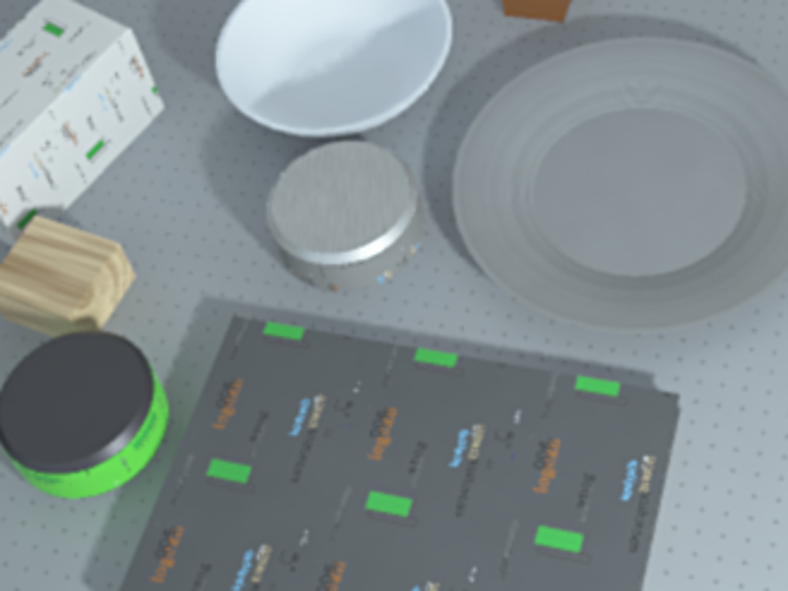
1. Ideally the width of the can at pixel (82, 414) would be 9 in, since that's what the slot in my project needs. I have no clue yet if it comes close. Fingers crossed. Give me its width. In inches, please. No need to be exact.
I'd put it at 3 in.
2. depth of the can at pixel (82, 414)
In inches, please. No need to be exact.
I'd say 32 in.
